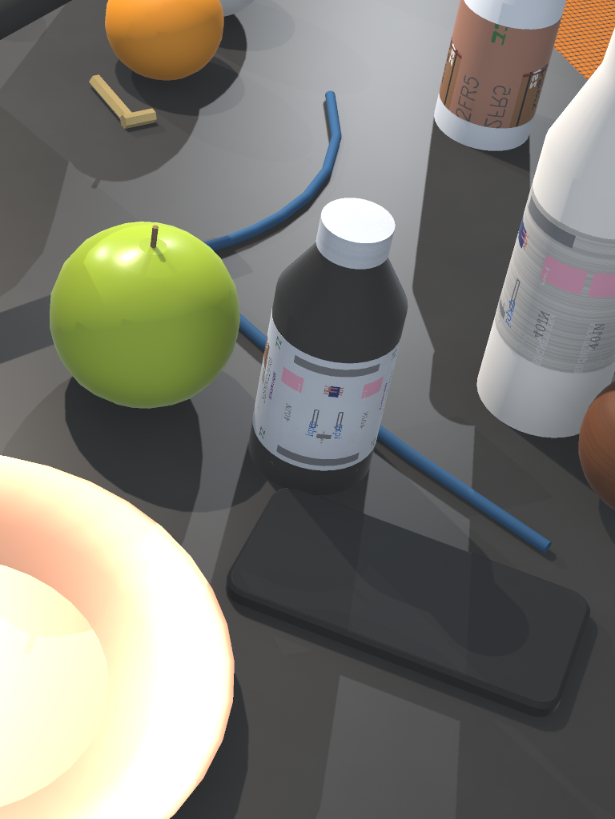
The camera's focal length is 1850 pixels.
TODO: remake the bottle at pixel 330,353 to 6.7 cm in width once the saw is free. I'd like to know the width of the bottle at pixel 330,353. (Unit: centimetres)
About 5.4 centimeters.
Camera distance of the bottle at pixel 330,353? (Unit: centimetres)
About 74.9 centimeters.
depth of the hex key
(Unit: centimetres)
About 98.9 centimeters.
